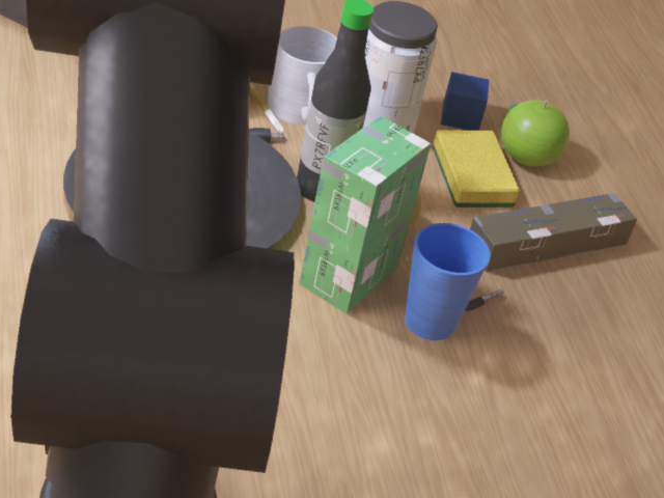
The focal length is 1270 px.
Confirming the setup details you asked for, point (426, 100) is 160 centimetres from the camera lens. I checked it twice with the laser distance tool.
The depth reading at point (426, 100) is 160 centimetres.
